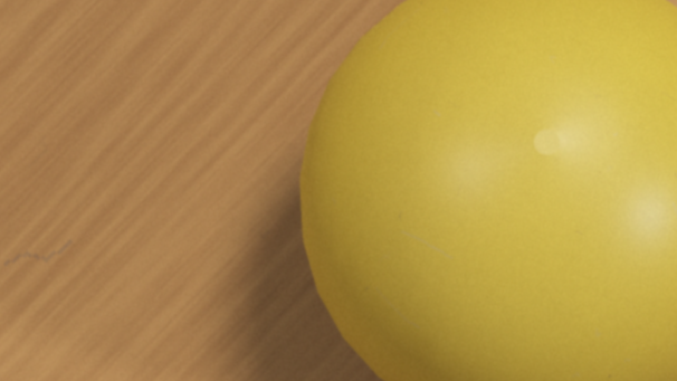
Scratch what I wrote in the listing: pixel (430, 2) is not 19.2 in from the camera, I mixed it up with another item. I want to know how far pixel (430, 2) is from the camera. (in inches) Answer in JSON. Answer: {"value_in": 20.2}
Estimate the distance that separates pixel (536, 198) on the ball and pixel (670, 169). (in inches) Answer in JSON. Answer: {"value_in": 0.7}
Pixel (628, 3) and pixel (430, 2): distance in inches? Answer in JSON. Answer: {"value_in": 1.1}
